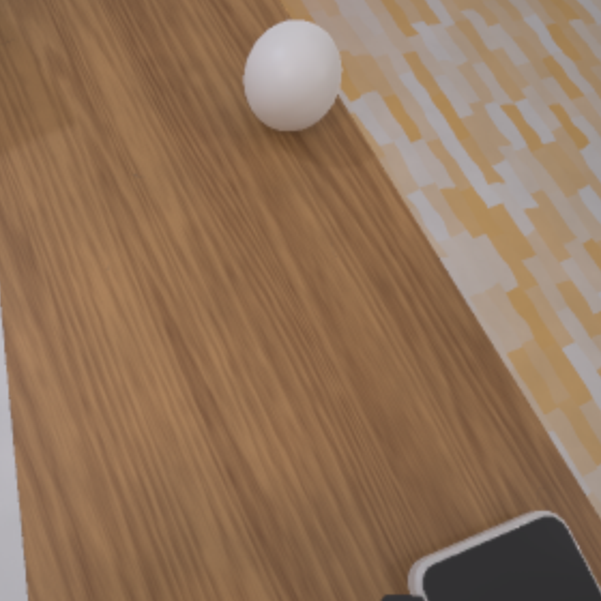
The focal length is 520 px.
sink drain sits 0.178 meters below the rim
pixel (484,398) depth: 0.234 meters
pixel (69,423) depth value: 0.178 meters
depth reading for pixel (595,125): 1.357 meters
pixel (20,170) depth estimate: 0.219 meters
